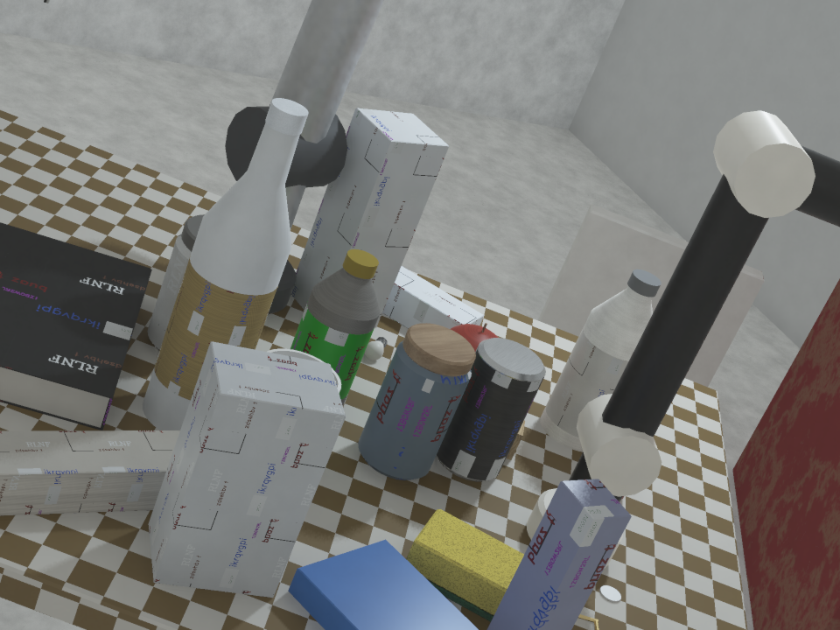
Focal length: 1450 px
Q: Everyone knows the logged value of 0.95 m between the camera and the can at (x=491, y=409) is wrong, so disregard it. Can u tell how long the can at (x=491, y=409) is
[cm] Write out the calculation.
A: Distance from the camera: about 132.7 cm
Edge pixels: (460, 476), (519, 343)
Size in the image = sqrt((519 - 460)^2 + (476 - 343)^2) = 145 px
Real size = distance from the camera * size in the image / focal length = 132.7 * 145 / 1450 = 13.3 cm
